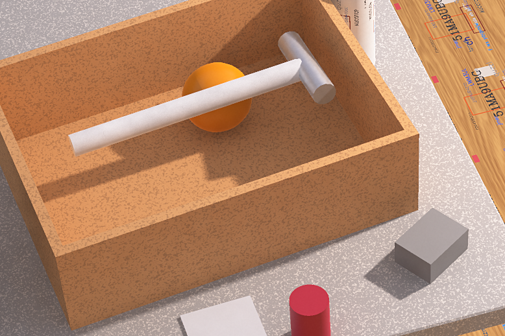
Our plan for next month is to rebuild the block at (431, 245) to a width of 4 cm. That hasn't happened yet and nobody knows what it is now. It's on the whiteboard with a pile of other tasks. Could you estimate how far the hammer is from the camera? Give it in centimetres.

200 cm

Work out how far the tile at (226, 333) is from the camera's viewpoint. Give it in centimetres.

189 cm

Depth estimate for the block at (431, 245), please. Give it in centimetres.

191 cm

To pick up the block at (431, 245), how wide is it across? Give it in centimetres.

7 cm

